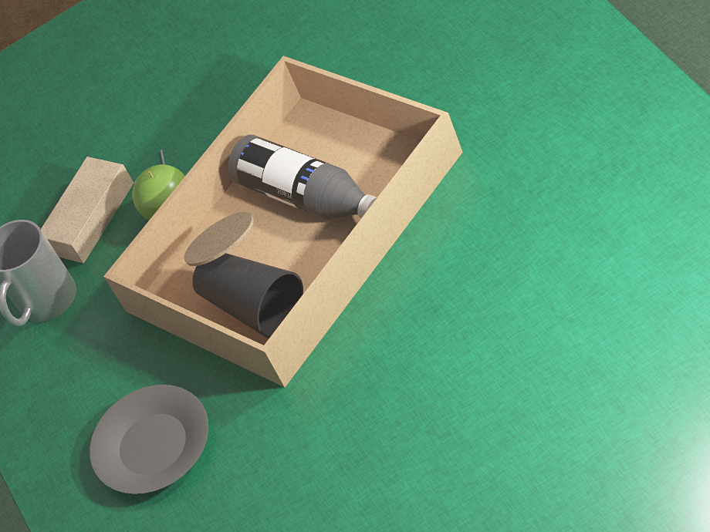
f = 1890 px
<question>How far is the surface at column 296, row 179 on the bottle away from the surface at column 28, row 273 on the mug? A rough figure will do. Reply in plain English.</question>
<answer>Going straight from the surface at column 296, row 179 on the bottle to the surface at column 28, row 273 on the mug covers 35 cm.</answer>
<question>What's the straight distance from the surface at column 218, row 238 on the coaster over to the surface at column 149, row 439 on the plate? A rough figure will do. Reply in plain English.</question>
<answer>From the surface at column 218, row 238 on the coaster to the surface at column 149, row 439 on the plate it is 26 cm.</answer>
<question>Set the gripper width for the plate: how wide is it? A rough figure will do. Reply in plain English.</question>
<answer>For the plate, the width is 15 cm.</answer>
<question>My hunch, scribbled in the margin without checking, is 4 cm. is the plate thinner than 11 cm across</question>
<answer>no</answer>
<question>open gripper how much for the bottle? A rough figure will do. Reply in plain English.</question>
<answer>The physical width of the bottle comes out to 6 cm.</answer>
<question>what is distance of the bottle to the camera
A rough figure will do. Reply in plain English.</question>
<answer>The bottle is at a depth of 230 cm.</answer>
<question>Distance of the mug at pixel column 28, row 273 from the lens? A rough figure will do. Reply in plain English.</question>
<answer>Measured from the camera, the mug at pixel column 28, row 273 is 232 cm away.</answer>
